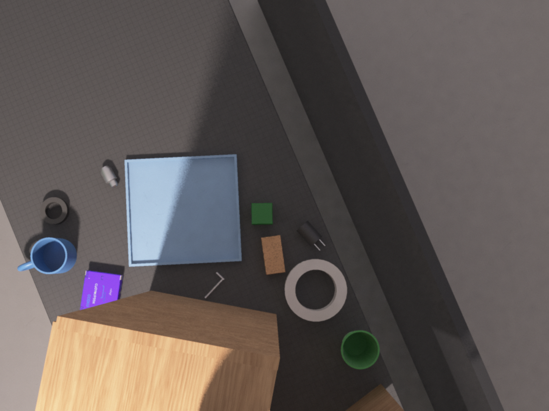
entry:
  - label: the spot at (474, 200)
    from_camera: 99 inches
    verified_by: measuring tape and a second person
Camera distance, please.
99 inches
